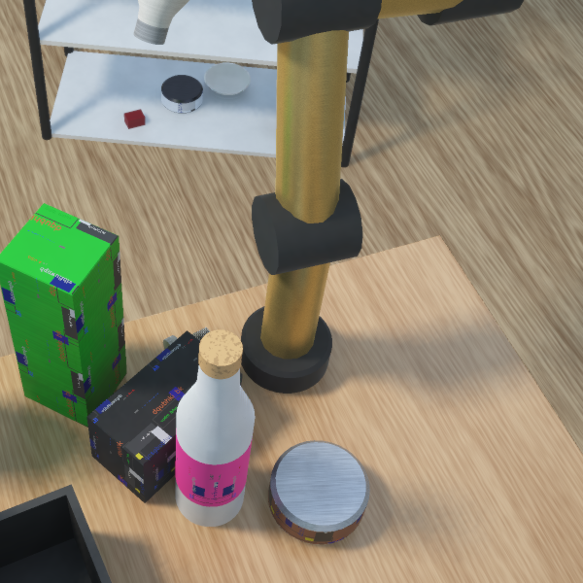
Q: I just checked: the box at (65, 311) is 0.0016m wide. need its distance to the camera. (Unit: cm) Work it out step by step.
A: 0.0016m can't be right, so I'll go by the picture.
True size ≈ 9.6 cm
Endpoints: (8, 318), (123, 311)
Size in pixels = √((123 − 8)² + (318 − 311)²) = 115 px
Focal length ≈ 1000 px
Depth = focal length × true size / size in pixels = 1000 × 9.6 / 115 = 83.5 cm
